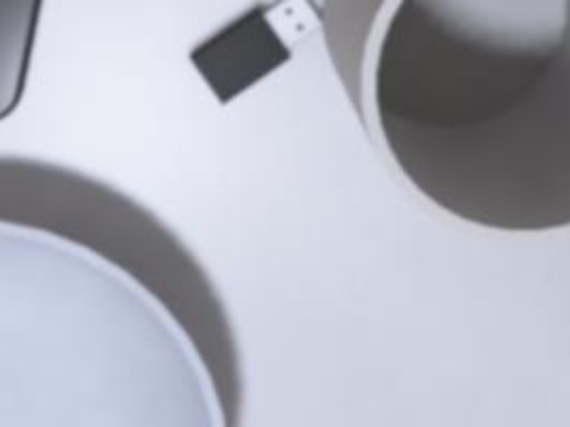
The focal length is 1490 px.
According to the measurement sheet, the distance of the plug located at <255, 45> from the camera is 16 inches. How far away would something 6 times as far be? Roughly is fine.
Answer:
Going by the figure you gave, it's 96 inches.
